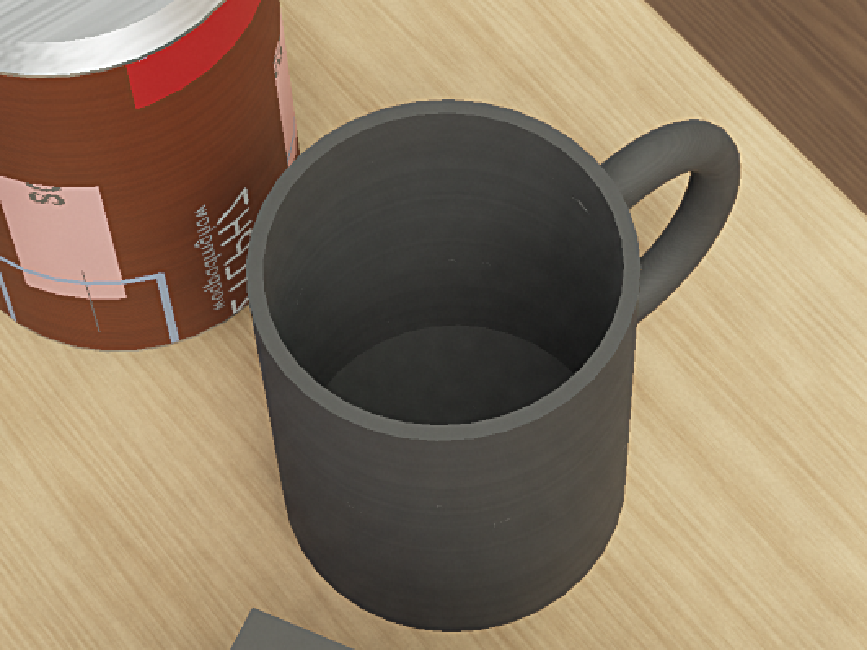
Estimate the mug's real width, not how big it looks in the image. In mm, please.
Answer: 77 mm
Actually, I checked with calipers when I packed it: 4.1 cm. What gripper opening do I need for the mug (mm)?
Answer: 41 mm
